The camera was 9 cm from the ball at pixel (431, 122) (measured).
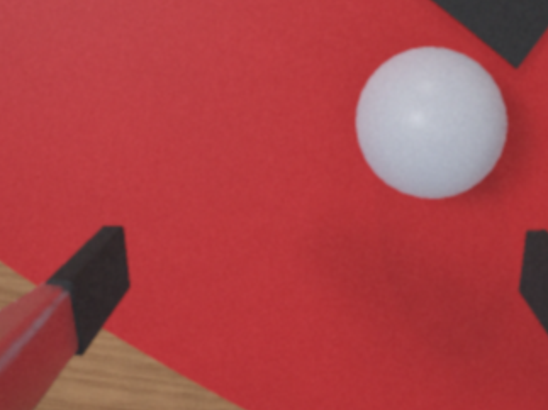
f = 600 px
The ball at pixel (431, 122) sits 9 cm from the camera.
